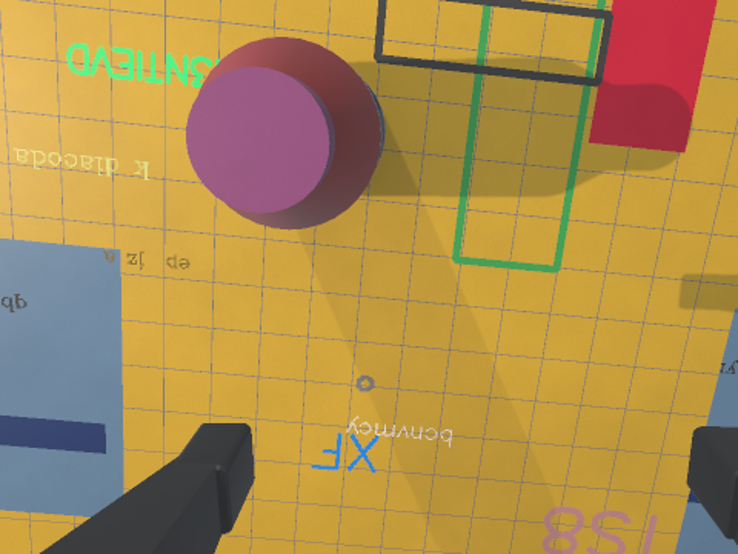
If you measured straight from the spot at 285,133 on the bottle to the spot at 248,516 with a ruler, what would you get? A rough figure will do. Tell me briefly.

approx 0.21 m

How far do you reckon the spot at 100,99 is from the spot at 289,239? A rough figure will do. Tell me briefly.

0.09 m or so.

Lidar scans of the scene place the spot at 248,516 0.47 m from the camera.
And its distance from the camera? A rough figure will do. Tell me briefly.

0.47 m.

